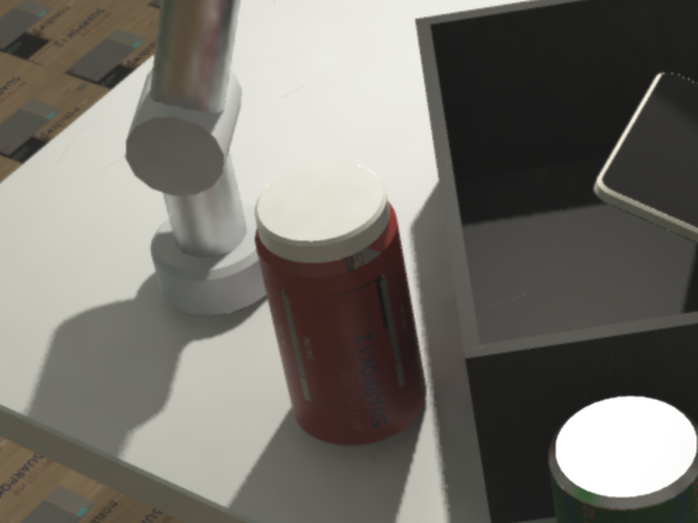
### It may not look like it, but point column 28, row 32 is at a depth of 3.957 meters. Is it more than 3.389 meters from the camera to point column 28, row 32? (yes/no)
Yes.

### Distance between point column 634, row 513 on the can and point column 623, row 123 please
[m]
Around 0.555 meters.

